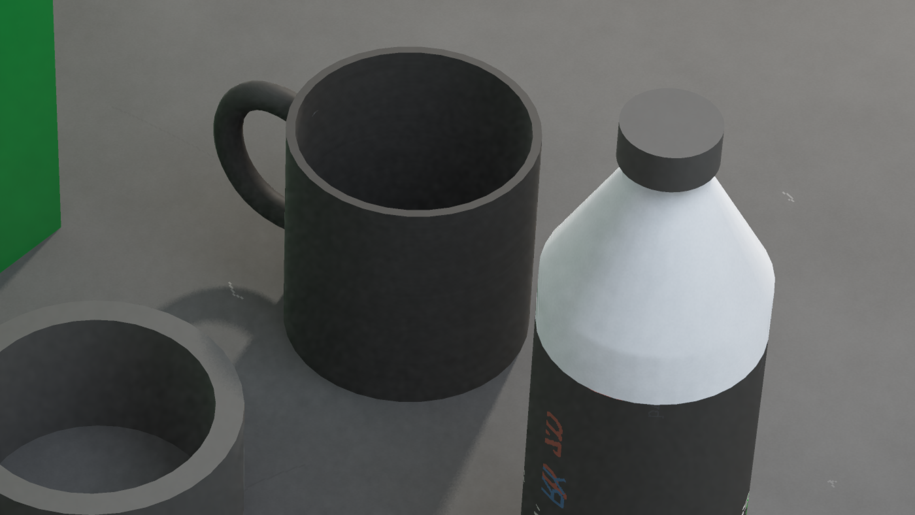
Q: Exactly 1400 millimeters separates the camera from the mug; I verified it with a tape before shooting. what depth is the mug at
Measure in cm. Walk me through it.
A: Distance = 140.0 cm, as given
So the depth is 140.0 cm.
